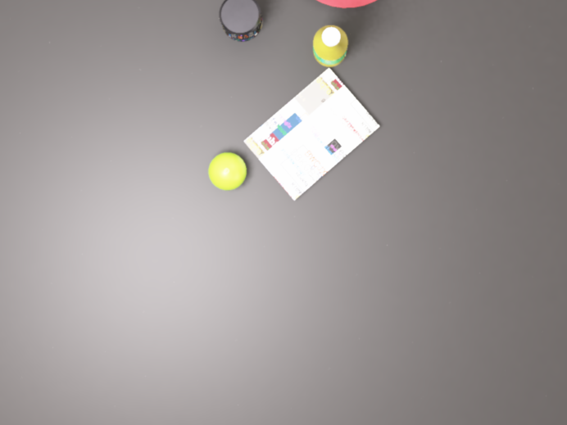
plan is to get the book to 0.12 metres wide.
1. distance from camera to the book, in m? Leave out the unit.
3.28
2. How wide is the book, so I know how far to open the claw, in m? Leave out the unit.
0.14
